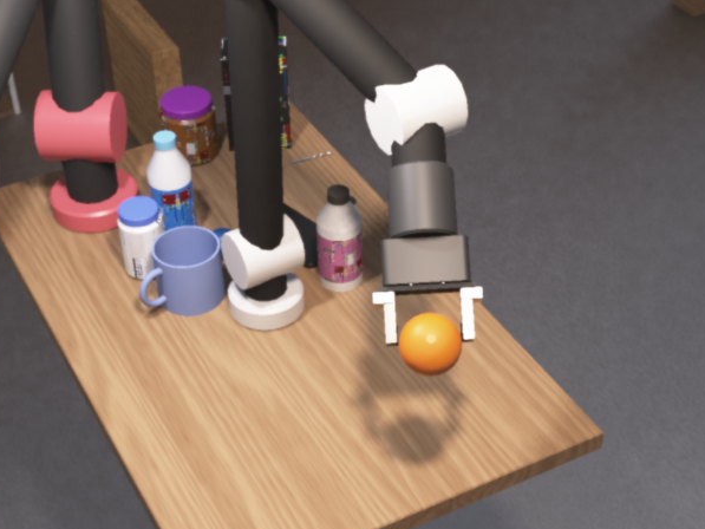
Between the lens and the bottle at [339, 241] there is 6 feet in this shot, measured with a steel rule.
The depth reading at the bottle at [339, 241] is 6 feet.
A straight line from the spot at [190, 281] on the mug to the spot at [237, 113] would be 1 foot long.
